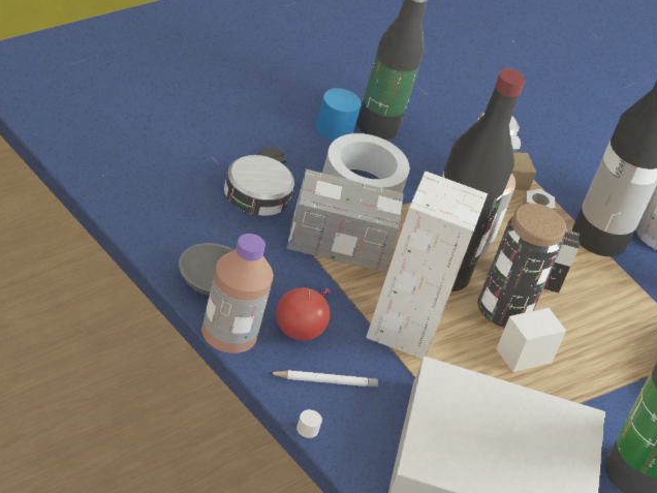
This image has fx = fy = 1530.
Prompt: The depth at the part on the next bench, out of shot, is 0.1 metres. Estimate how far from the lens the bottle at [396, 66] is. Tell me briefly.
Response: Roughly 2.01 metres.

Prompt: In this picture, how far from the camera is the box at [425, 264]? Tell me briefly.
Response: Around 1.7 metres.

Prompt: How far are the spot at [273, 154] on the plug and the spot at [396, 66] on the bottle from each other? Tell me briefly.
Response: The distance is about 0.2 metres.

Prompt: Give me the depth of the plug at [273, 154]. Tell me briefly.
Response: The plug at [273, 154] sits about 2 metres away.

